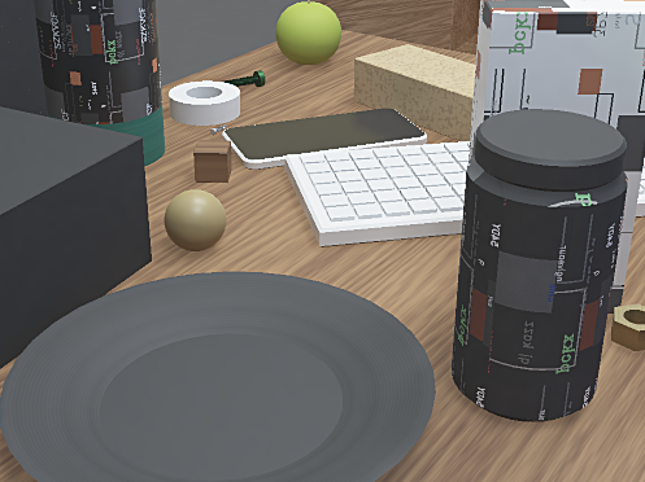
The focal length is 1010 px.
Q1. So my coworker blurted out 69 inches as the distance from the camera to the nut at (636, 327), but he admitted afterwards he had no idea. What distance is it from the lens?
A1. 21.8 inches

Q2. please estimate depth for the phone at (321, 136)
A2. 32.1 inches

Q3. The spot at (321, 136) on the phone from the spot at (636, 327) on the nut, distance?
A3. 13.4 inches

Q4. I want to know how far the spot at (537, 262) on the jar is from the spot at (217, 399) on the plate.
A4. 6.9 inches

